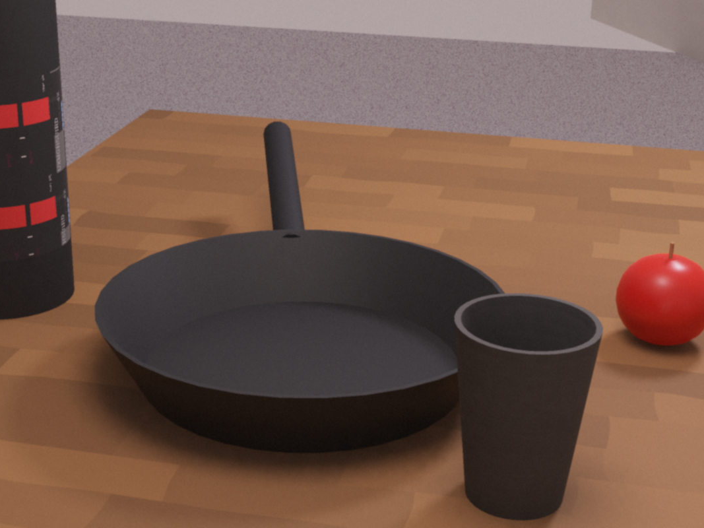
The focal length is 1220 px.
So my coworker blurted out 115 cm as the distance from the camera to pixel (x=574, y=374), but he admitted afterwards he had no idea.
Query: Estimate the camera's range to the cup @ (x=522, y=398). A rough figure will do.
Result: Somewhere near 55 cm.
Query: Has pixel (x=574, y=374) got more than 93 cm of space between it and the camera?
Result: no
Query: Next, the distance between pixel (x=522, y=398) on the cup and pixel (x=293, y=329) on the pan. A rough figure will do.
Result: About 25 cm, straight-line.
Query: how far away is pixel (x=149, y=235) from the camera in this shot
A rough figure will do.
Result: Estimated at 93 cm.
